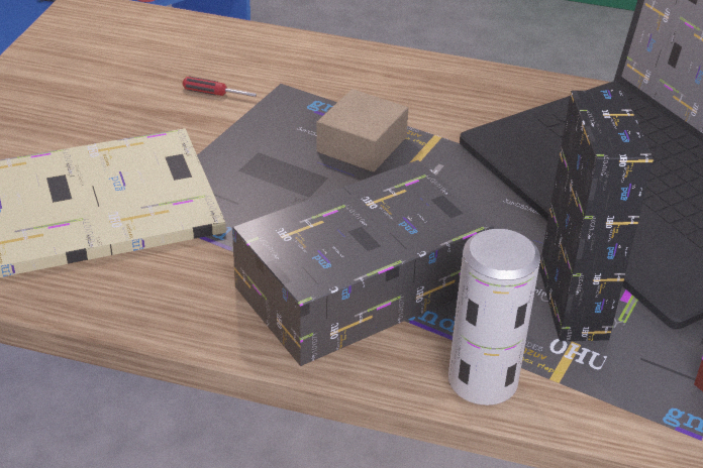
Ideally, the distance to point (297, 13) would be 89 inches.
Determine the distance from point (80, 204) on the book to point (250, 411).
40.2 inches.
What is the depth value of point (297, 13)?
120 inches.
